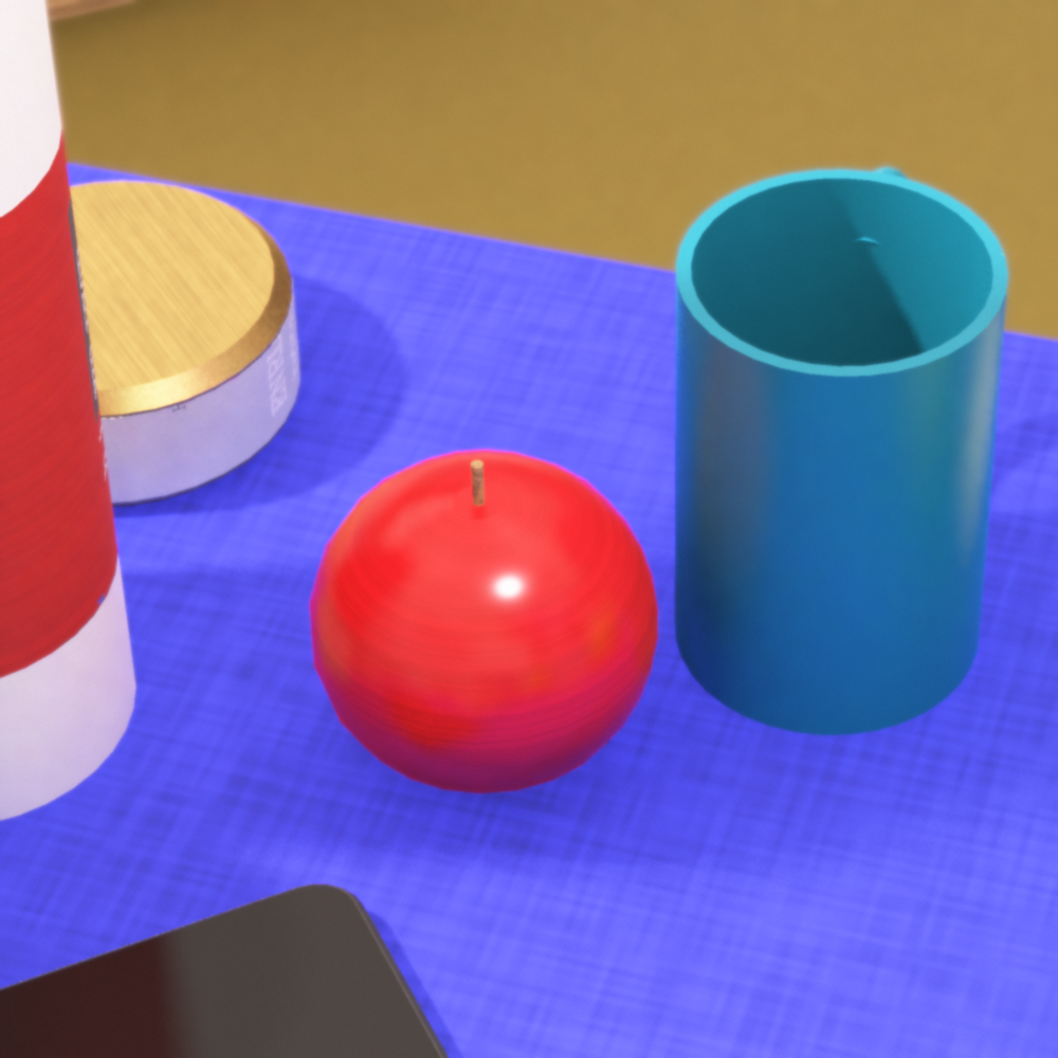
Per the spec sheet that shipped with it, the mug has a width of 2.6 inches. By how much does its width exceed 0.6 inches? 2 inches
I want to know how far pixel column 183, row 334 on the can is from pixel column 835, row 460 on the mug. 6.9 inches
